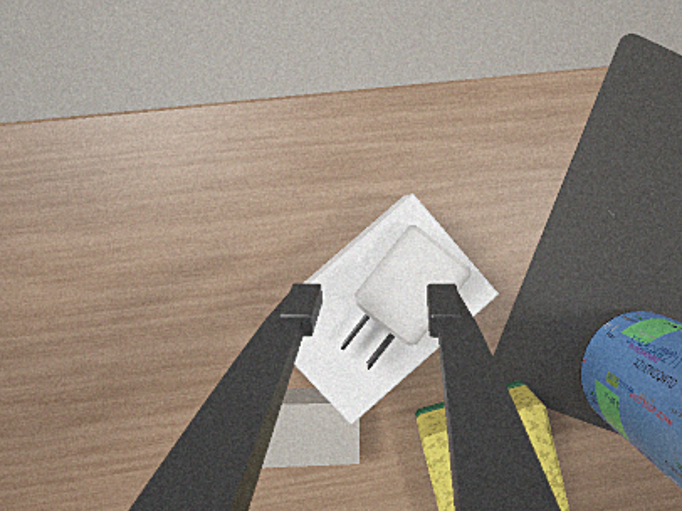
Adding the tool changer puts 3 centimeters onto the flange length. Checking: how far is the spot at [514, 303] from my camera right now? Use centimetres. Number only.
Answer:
23.5
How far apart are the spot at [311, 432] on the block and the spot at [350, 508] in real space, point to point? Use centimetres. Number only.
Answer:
5.8
